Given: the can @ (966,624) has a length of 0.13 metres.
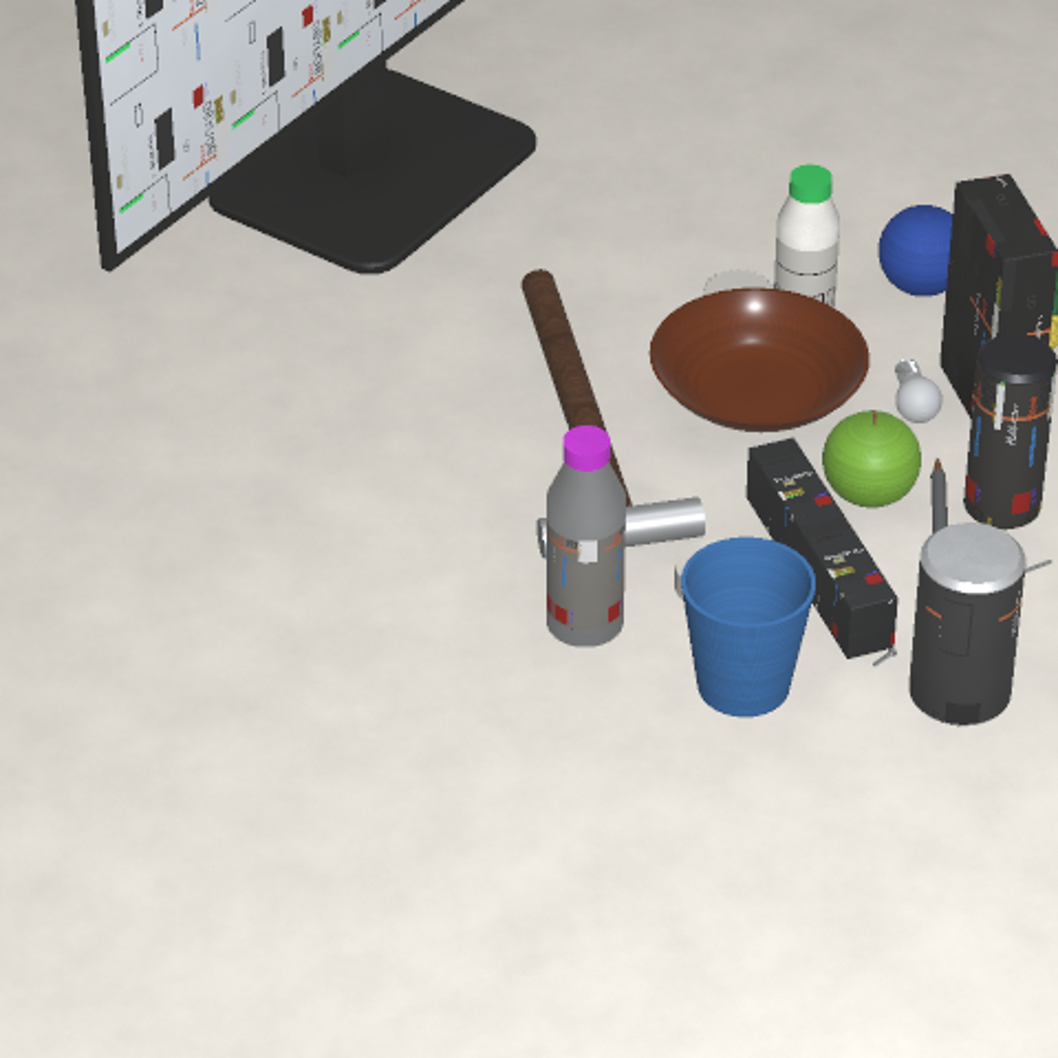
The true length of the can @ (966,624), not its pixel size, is 0.13 metres.
